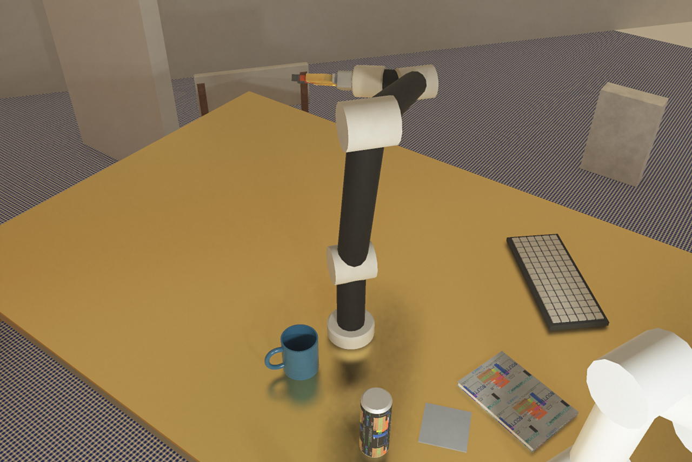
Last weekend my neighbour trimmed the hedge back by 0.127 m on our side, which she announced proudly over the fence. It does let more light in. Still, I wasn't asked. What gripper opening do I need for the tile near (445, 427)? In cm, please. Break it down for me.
Depth ≈ 119.9 cm
Endpoints: (422, 422), (469, 432)
Size in pixels = √((469 − 422)² + (432 − 422)²) = 48 px
Focal length ≈ 660 px
Real size = depth × size in pixels ÷ focal length = 119.9 × 48 ÷ 660 = 8.7 cm
